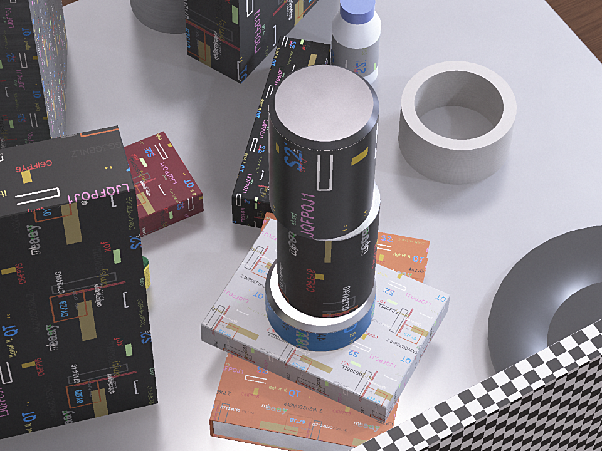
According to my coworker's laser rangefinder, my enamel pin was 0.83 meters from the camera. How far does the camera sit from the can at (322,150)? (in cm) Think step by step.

Real size ≈ 7.2 cm
Endpoints: (269, 152), (375, 152)
Size in pixels = 375 - 269 = 106 px
Focal length ≈ 1840 px
Depth = focal length × real size / size in pixels = 1840 × 7.2 / 106 = 125.0 cm
